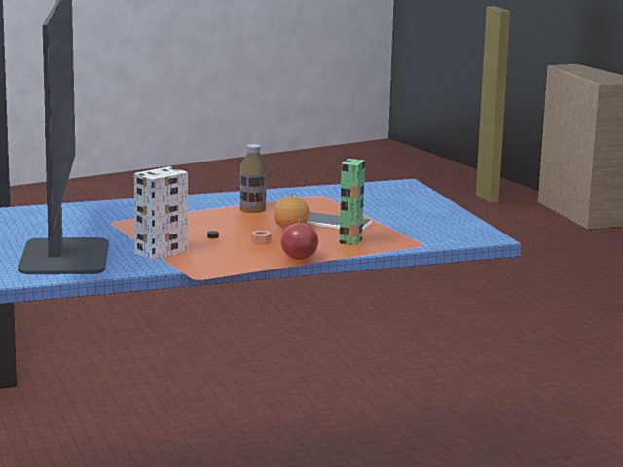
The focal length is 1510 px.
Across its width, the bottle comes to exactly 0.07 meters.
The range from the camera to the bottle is 4.17 meters.
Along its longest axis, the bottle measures 0.19 meters.
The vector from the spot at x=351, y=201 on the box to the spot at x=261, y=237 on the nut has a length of 0.25 meters.
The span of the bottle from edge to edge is 0.07 meters.
